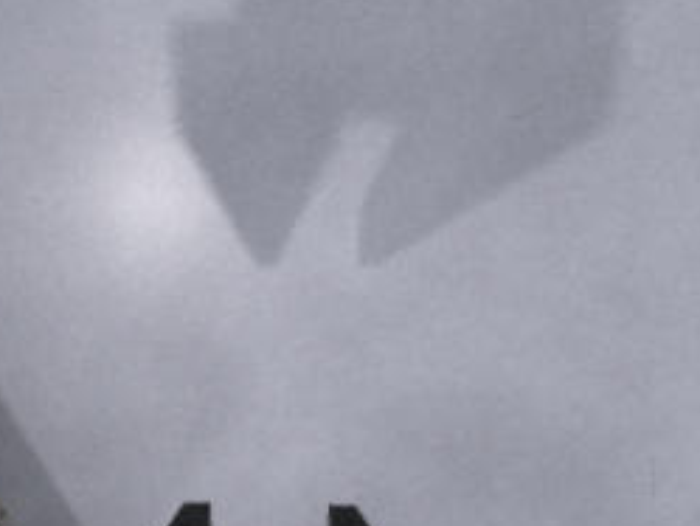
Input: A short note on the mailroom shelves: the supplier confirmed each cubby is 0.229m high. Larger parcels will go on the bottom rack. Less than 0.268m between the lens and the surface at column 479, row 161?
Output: yes
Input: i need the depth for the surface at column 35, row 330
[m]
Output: roughly 0.194m
